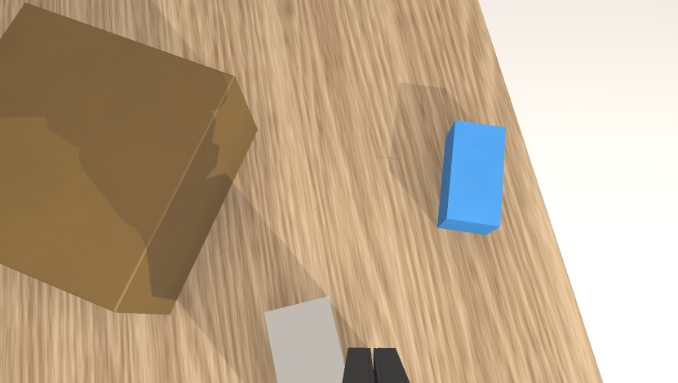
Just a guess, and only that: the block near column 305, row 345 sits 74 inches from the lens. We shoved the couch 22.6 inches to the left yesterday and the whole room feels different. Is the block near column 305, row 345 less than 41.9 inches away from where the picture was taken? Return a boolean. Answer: True
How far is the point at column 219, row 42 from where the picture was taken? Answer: 13 inches
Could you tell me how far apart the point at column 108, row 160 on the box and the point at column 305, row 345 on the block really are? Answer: 5.6 inches
